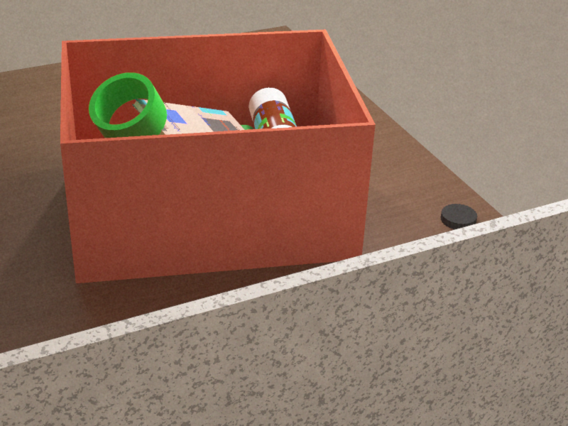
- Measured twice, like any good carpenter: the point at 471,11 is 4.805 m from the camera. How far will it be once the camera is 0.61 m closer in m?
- 4.195 m
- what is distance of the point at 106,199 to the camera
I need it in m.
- 1.316 m
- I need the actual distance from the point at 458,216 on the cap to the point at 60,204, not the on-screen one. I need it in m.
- 0.641 m
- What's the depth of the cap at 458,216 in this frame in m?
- 1.541 m
